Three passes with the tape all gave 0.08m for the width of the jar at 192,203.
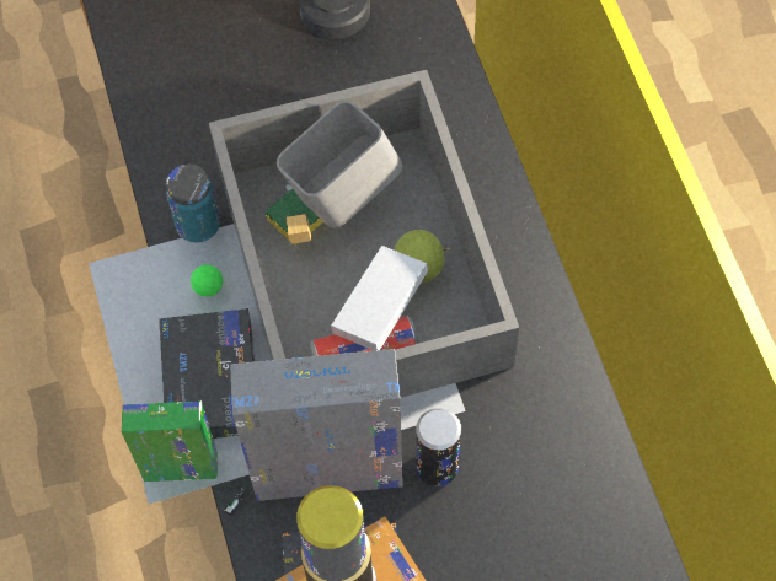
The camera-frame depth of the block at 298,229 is 2.83m.
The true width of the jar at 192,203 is 0.08m.
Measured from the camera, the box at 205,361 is 2.75m away.
